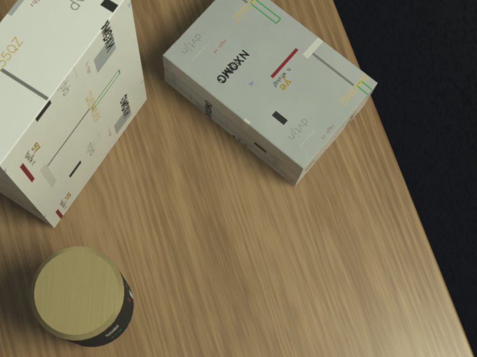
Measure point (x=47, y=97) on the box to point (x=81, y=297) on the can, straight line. 0.17 m
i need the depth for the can 0.62 m
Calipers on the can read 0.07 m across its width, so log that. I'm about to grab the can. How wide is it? 0.07 m
